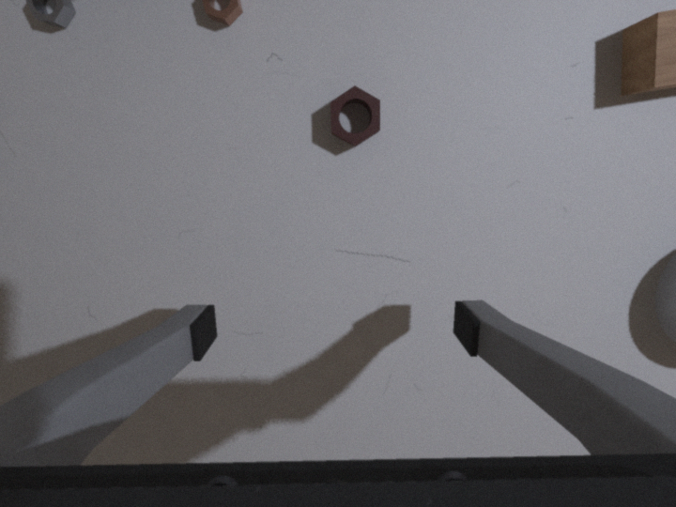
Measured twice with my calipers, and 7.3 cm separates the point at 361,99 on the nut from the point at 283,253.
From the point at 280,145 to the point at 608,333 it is 17.7 cm.
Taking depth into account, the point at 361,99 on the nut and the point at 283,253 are 7.3 cm apart.
